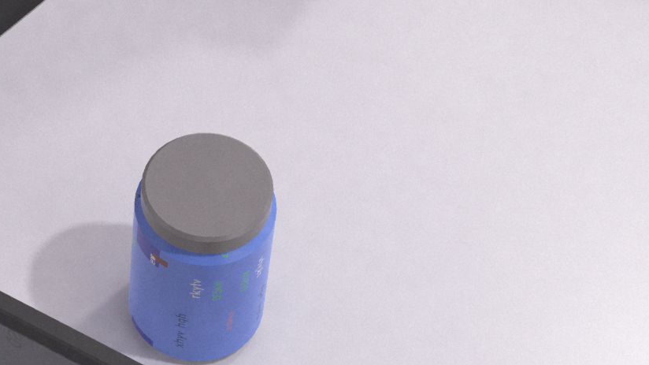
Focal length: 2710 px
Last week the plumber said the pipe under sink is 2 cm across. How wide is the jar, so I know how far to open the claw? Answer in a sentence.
For the jar, the width is 7 cm.
